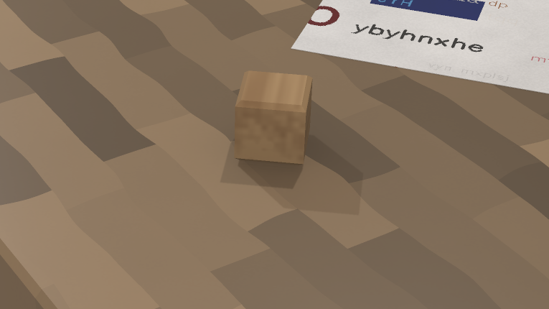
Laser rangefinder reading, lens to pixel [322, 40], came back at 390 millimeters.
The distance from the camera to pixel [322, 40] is 390 millimeters.
